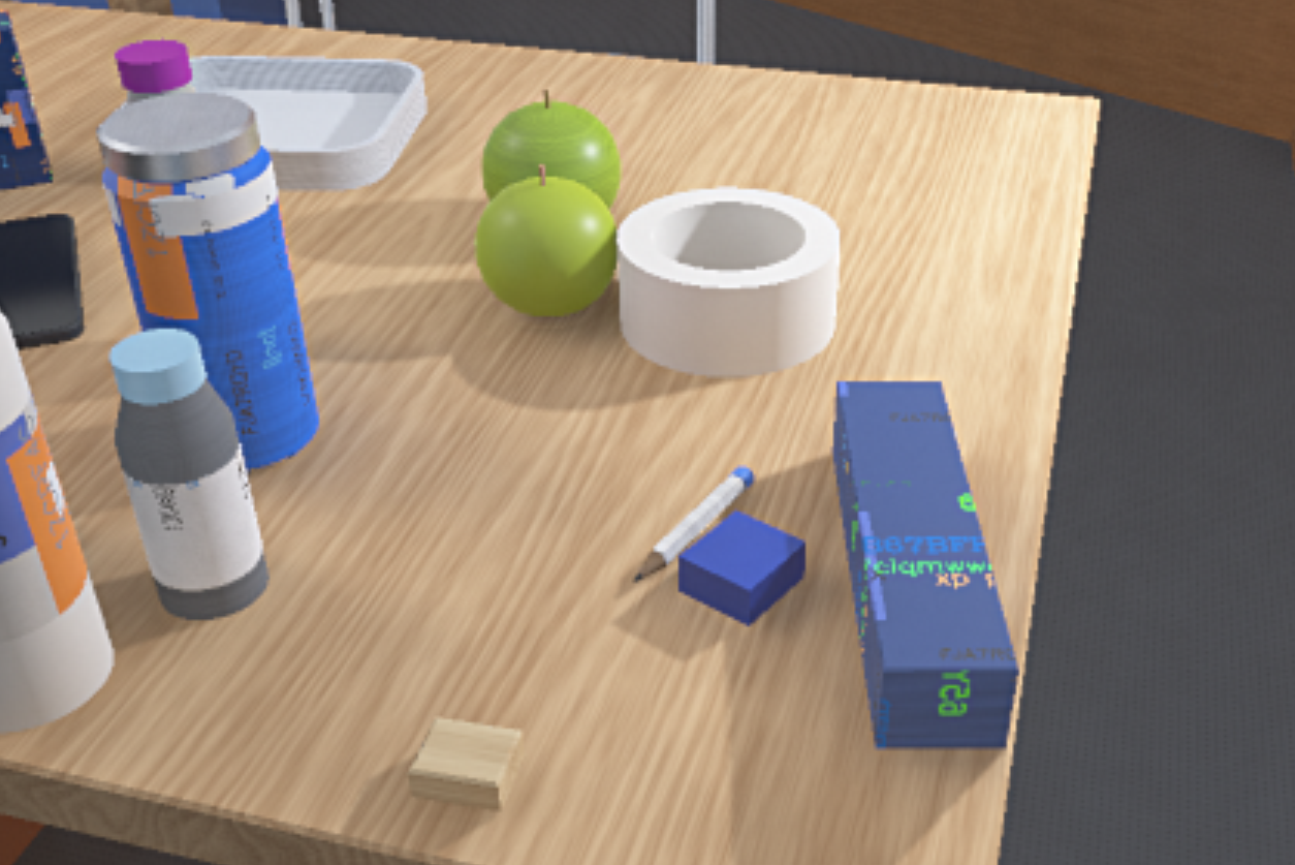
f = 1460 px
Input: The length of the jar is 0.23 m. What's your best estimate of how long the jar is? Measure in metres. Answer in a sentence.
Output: The longest visible dimension of the jar is 0.23 m.
